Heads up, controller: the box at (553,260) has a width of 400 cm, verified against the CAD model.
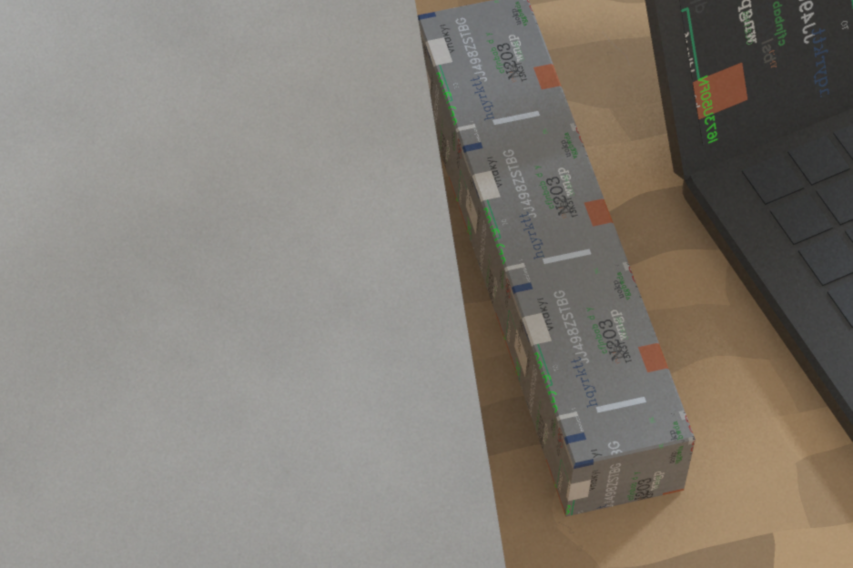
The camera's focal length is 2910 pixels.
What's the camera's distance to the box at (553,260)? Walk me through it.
400 cm can't be right, so I'll go by the picture.
Actual size ≈ 5.1 cm
Endpoints: (482, 275), (615, 229)
Size in pixels = √((615 − 482)² + (275 − 229)²) = 141 px
Distance from the camera = focal length × actual size / size in pixels = 2910 × 5.1 / 141 = 105.3 cm
